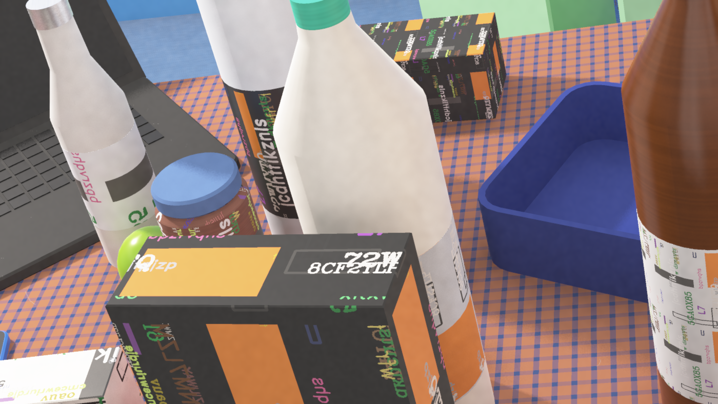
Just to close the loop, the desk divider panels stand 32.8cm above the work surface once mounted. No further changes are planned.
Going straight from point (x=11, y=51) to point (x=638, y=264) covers 68.8cm.
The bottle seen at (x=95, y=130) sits 101.8cm from the camera.
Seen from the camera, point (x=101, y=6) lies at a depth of 133.8cm.
